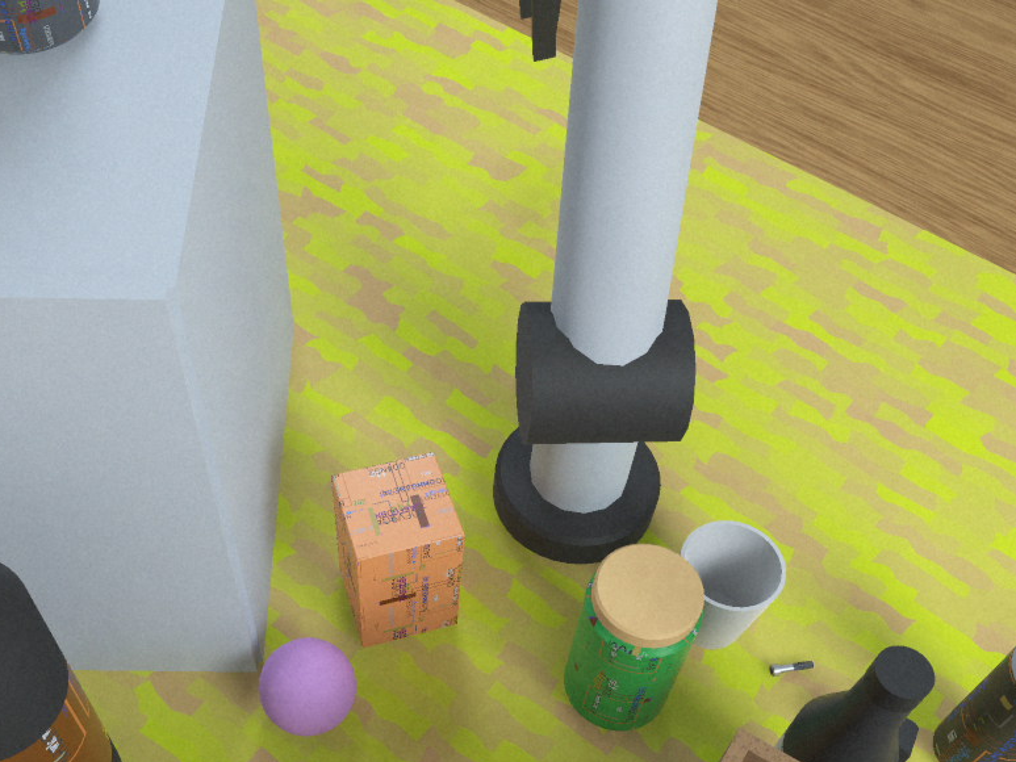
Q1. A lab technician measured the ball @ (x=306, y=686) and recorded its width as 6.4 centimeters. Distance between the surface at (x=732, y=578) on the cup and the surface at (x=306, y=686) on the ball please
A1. 32.7 centimeters.

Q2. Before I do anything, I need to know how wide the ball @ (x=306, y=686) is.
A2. 6.4 centimeters.

